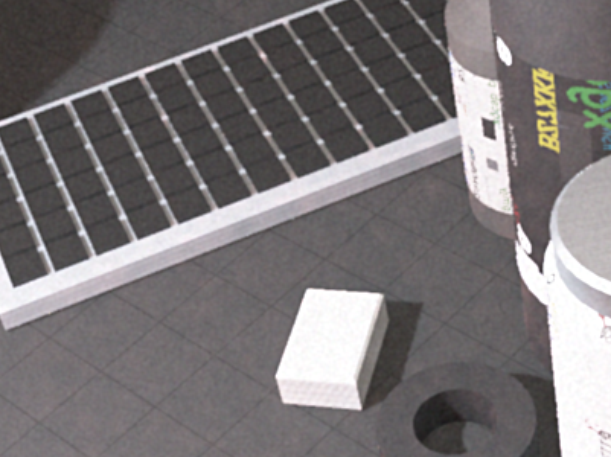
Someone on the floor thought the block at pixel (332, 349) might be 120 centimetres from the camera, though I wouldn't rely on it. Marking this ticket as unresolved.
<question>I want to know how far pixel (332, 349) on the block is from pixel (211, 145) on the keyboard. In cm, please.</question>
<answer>14.9 centimetres</answer>
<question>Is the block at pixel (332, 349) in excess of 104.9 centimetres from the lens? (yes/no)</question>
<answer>No</answer>
